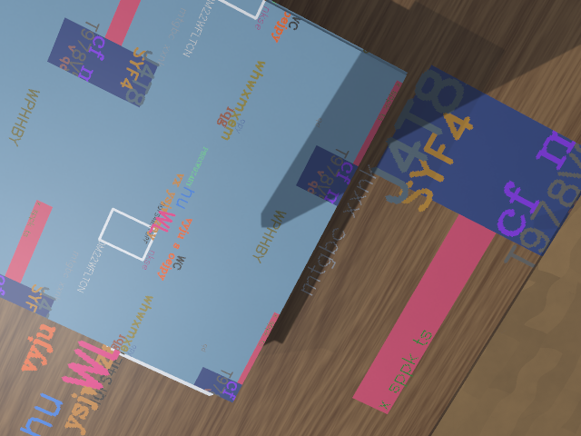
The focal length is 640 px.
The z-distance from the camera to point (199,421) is 10 in.
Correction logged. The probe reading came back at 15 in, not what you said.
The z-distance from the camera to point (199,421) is 15 in.
